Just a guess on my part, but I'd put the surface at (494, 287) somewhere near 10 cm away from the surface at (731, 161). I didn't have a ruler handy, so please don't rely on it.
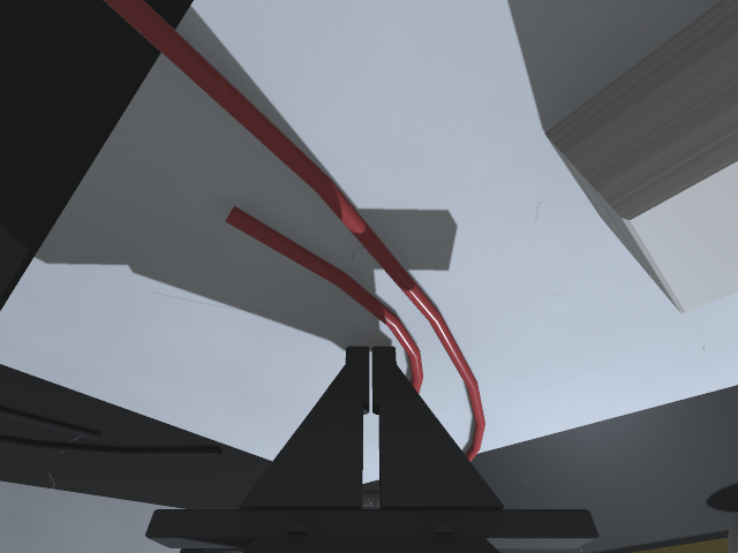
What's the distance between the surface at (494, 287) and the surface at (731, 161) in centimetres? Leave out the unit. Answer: 6.7
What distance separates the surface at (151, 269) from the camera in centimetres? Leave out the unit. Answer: 10.7
